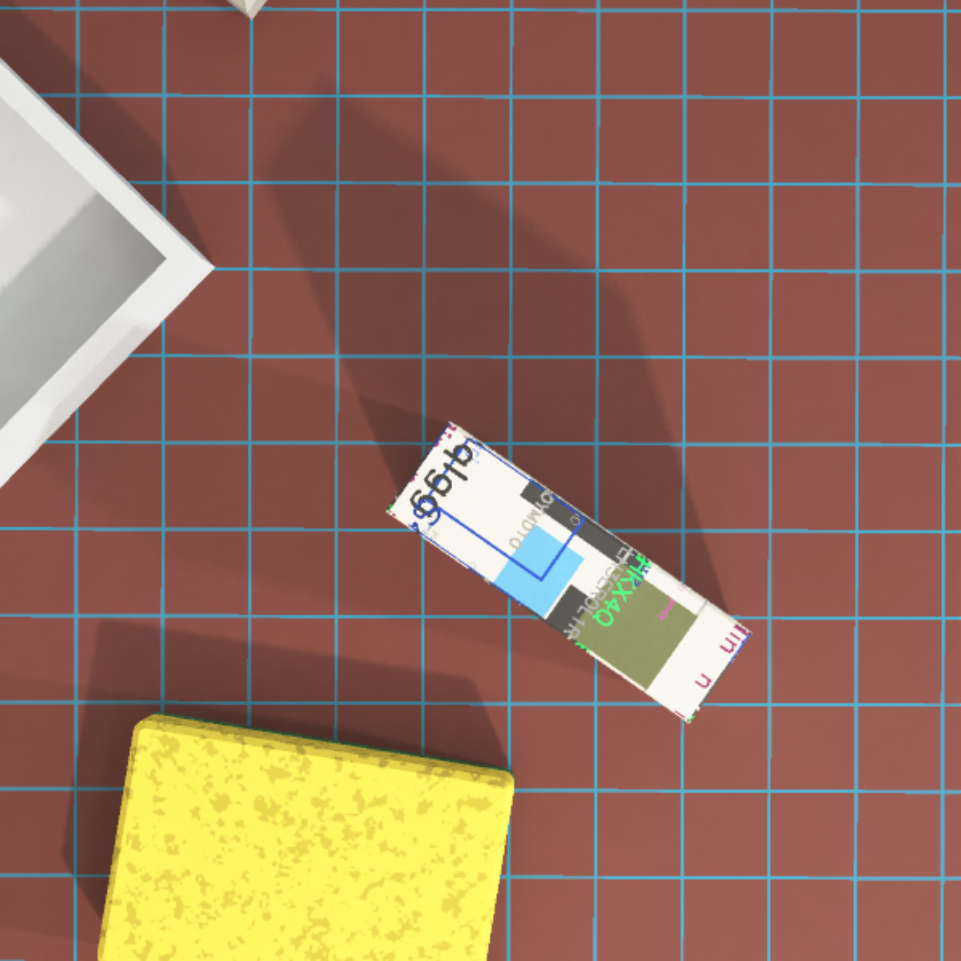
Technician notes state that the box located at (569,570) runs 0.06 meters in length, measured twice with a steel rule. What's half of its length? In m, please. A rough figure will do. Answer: Going by the figure you gave, it's 0.03 meters.
